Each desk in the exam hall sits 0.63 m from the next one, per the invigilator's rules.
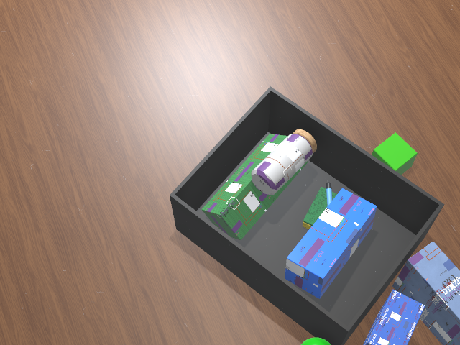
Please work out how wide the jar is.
0.06 m
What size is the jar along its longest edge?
0.15 m
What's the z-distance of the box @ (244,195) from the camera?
1.49 m
